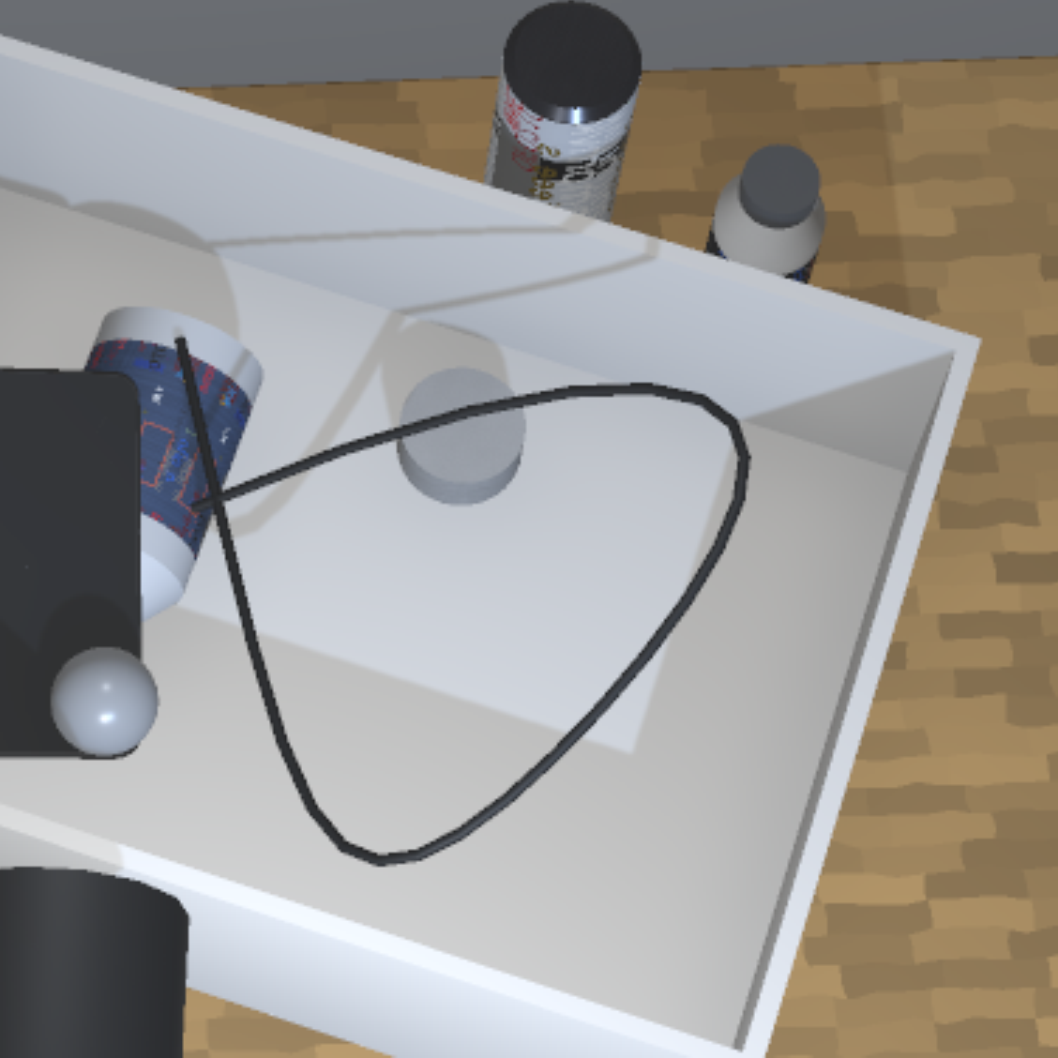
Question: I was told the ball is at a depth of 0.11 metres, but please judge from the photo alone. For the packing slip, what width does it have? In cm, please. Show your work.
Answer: Depth ≈ 165.0 cm
Edges: (52, 700), (156, 700)
Size in the image = 156 - 52 = 104 px
Focal length ≈ 4510 px
True size = depth * size in the image / focal length = 165.0 * 104 / 4510 = 3.8 cm
